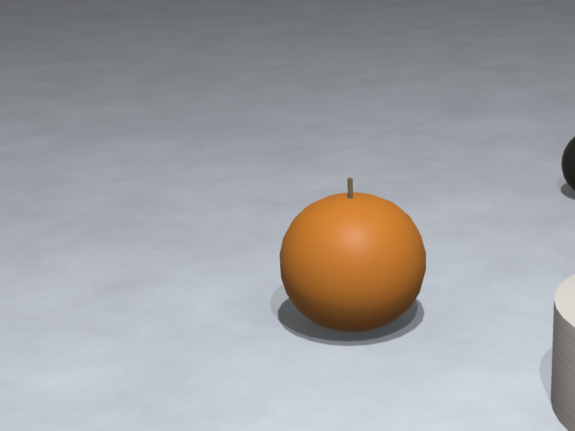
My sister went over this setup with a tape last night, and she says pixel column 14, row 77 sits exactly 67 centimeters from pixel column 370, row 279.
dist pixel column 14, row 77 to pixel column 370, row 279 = 67 centimeters
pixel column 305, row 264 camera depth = 44 centimeters
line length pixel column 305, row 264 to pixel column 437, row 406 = 7.9 centimeters
